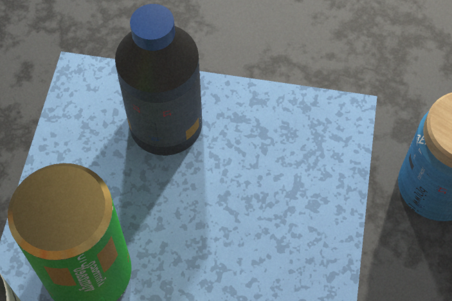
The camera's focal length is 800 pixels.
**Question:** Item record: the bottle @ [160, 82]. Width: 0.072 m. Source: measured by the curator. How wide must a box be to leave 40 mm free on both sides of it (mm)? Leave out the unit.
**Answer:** 152

